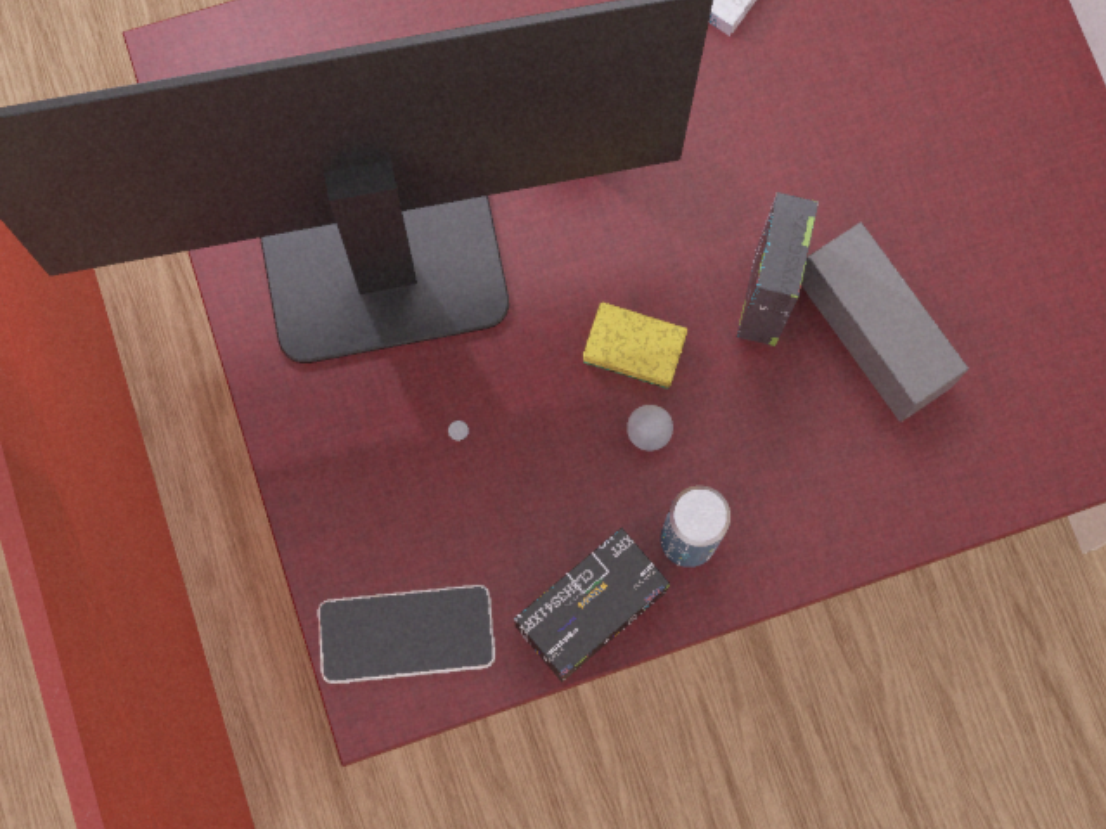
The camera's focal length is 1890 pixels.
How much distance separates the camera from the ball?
1.73 m
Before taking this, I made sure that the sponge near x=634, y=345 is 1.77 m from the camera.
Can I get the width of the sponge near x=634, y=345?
0.06 m
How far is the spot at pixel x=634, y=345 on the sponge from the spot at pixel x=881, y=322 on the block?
0.23 m
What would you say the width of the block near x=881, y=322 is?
0.08 m
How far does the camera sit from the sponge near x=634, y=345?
1.77 m
